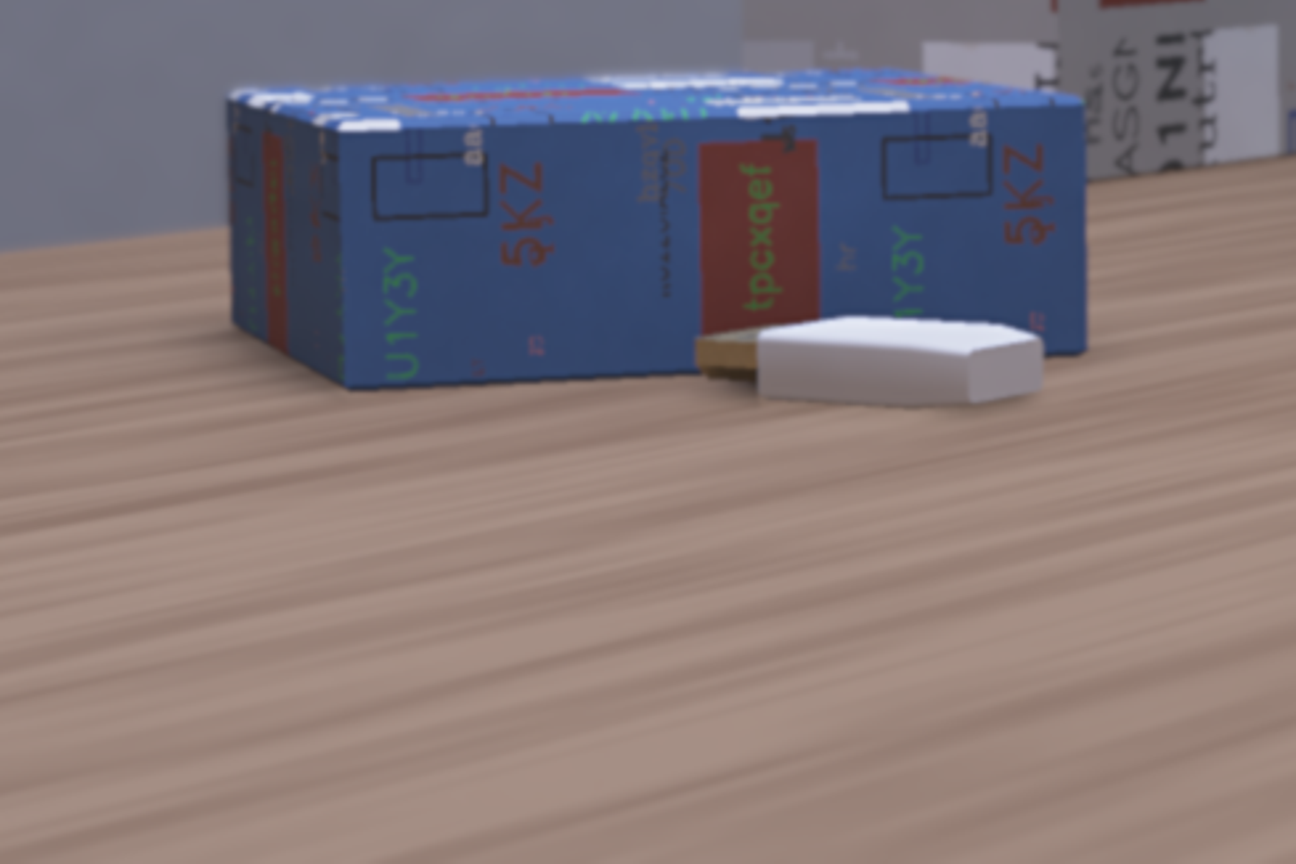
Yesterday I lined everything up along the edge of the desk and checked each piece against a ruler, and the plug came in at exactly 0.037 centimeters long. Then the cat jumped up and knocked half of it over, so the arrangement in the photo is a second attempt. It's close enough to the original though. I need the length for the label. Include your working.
0.037 centimeters can't be right, so I'll go by the picture.
Distance from the camera ≈ 49.7 cm
Opposite edges: (695, 363), (1040, 363)
Apparent size = 1040 - 695 = 345 px
Focal length ≈ 4850 px
Real size = distance from the camera · apparent size / focal length = 49.7 · 345 / 4850 = 3.5 cm
